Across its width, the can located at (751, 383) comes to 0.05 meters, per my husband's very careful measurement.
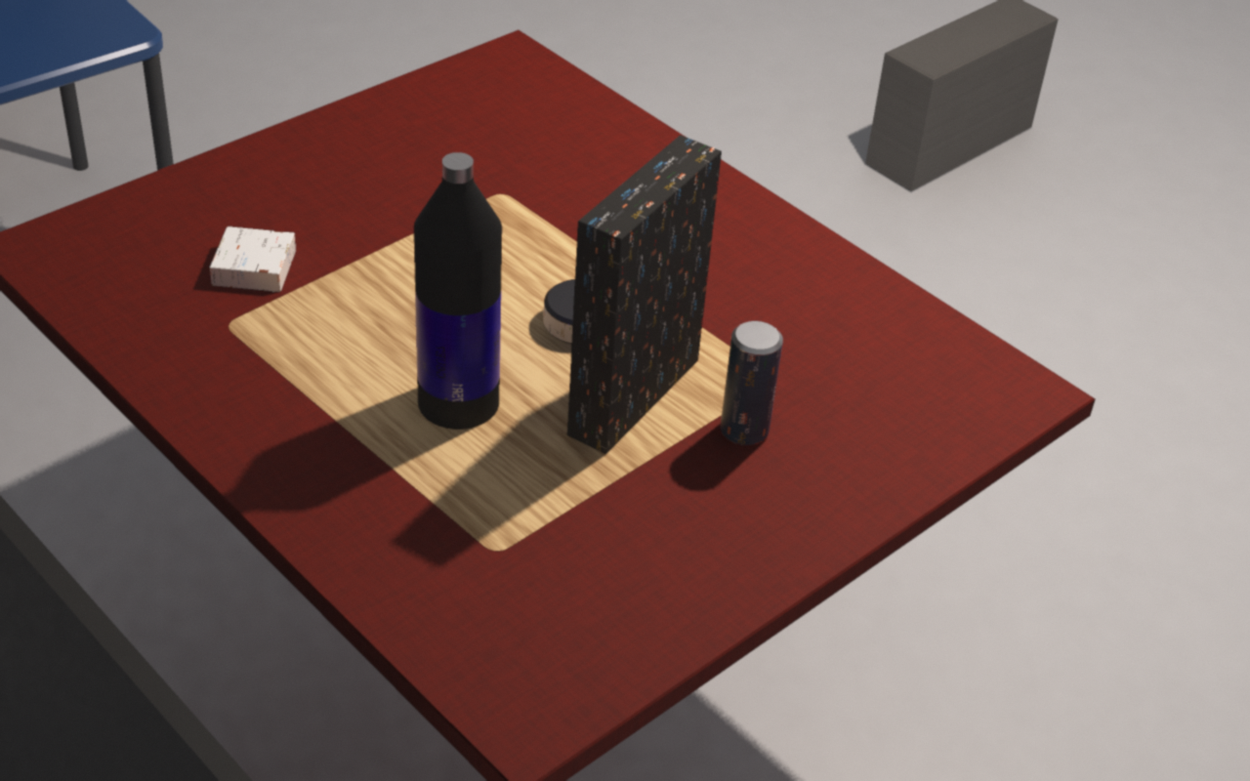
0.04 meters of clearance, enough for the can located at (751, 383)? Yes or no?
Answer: no
